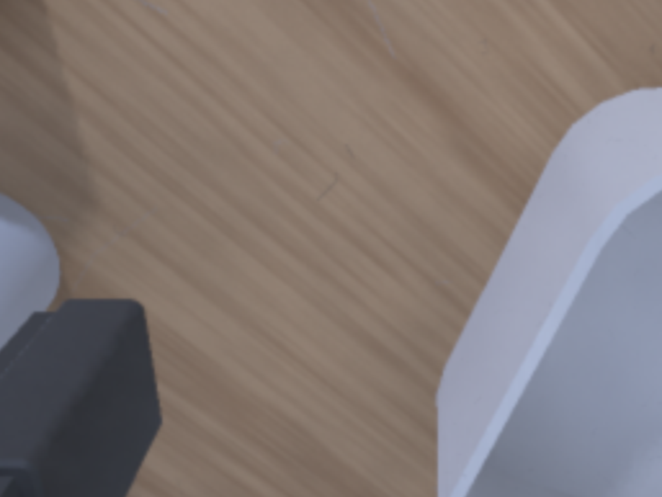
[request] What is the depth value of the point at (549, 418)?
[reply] 0.24 metres.
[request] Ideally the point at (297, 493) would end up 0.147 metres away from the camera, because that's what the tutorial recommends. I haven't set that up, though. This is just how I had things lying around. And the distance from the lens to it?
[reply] 0.267 metres.
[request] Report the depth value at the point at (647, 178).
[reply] 0.151 metres.
